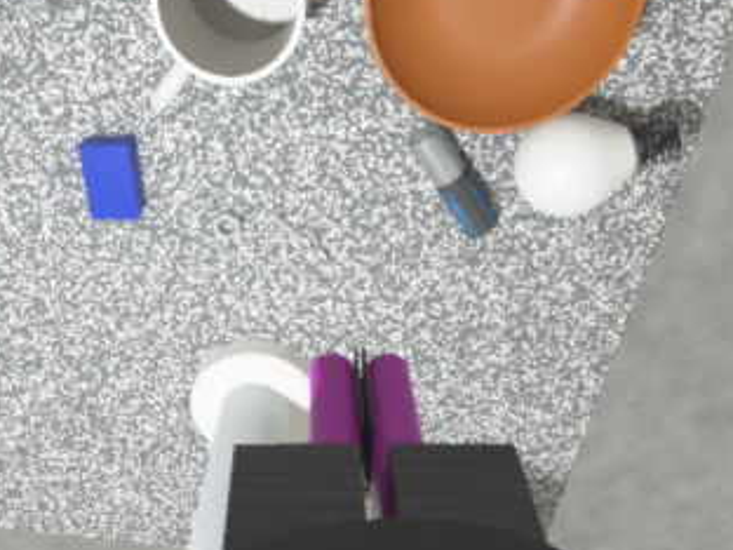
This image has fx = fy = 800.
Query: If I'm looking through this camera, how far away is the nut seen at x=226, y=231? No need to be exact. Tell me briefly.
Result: It's about 49 centimetres away.
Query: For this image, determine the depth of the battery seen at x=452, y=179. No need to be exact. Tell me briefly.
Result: I'd say 46 centimetres.
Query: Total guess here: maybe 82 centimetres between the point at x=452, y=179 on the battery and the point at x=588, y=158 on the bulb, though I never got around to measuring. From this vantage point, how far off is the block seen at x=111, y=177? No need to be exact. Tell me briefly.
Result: Maybe 46 centimetres.
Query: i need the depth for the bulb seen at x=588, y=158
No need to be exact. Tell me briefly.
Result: 42 centimetres.
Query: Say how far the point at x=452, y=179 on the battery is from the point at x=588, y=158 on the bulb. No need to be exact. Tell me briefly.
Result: It's about 8 centimetres.
